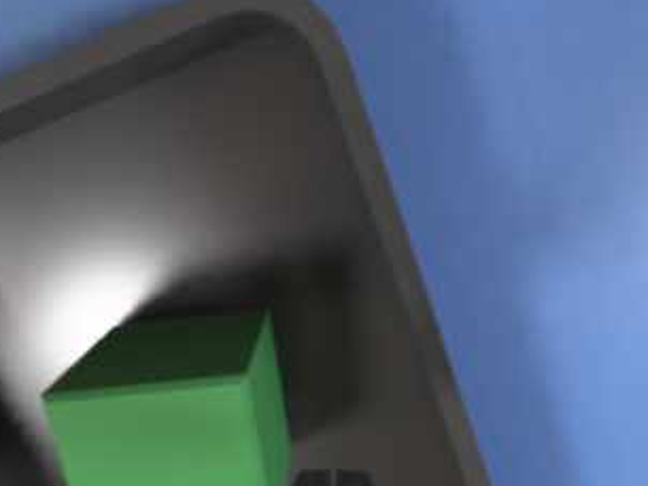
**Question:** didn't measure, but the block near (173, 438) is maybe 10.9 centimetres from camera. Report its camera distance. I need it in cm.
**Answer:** 12.1 centimetres

